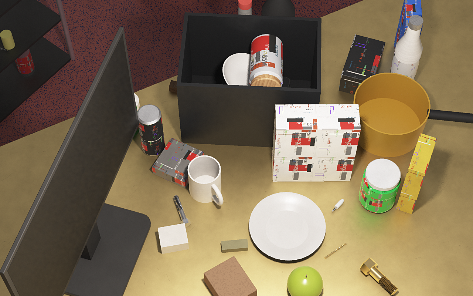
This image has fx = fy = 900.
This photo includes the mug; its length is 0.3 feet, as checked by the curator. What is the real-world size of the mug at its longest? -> 0.3 feet, going by the figure you gave.
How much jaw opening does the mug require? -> 0.2 feet
